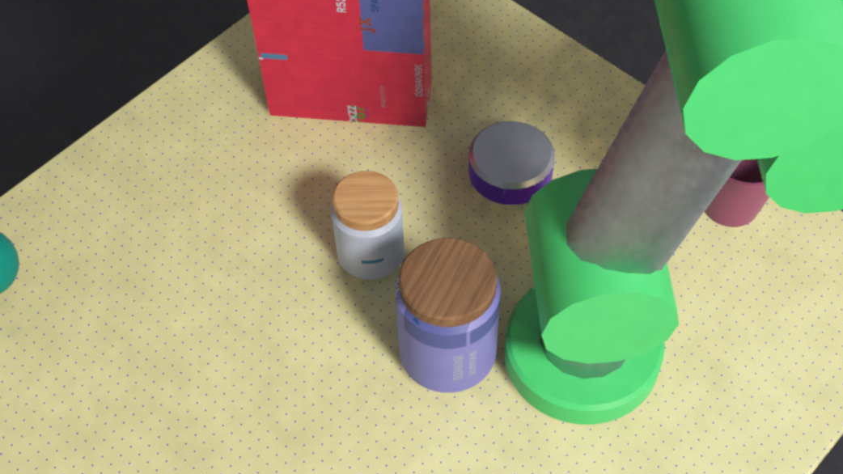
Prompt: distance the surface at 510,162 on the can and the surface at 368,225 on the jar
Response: ~7.2 inches

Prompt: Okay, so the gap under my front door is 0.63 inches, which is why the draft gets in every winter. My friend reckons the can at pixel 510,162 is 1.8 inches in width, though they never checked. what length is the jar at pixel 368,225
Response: ~4.1 inches

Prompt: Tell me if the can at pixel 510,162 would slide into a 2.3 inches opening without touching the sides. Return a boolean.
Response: false

